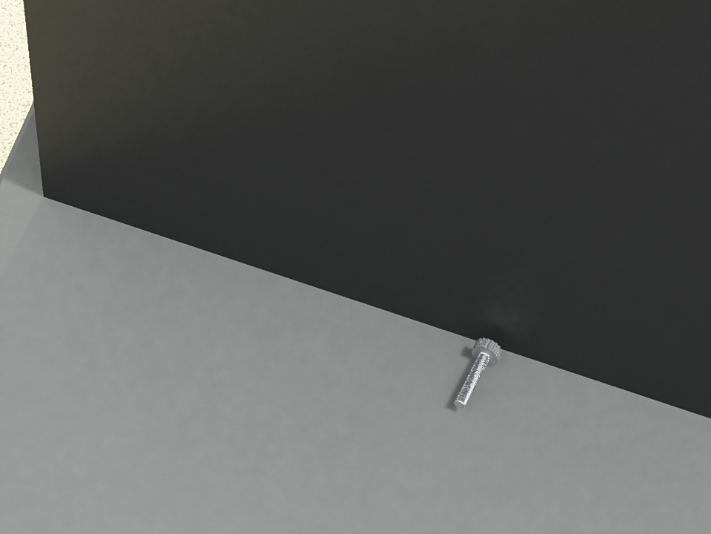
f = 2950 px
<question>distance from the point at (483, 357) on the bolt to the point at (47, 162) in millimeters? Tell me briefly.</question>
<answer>They're about 123 mm apart.</answer>
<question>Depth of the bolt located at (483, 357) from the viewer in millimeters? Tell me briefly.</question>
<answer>731 mm, roughly.</answer>
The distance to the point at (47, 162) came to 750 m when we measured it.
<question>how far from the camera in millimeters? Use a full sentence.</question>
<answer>About 753 mm, going by the photo. Is 750 m a typo?</answer>
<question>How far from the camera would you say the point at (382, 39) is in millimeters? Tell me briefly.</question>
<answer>Looks like 667 mm.</answer>
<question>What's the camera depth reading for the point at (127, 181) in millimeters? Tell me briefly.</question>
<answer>The point at (127, 181) sits about 746 mm away.</answer>
